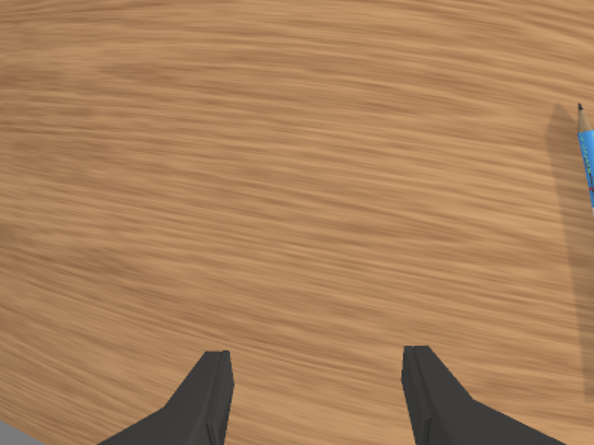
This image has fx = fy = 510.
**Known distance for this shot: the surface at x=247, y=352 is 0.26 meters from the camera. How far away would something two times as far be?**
0.52 meters

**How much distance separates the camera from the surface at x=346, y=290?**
0.239 meters

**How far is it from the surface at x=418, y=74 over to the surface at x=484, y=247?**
0.081 meters

